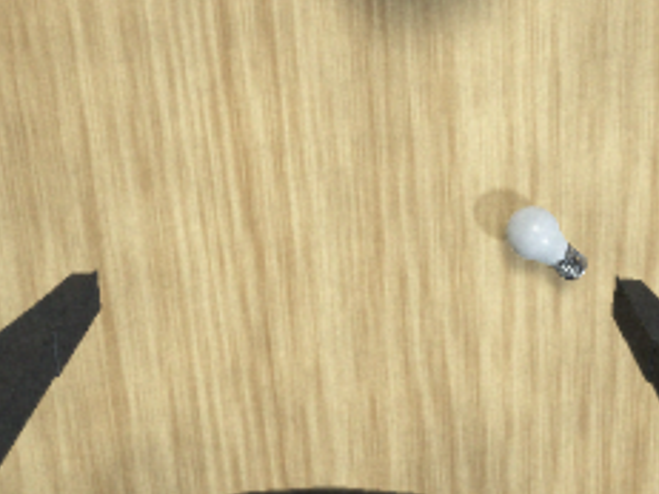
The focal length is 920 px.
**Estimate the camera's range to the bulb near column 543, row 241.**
roughly 13.5 inches

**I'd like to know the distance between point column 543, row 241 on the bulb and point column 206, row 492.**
roughly 6.6 inches

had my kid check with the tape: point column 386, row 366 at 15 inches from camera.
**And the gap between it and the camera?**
15 inches

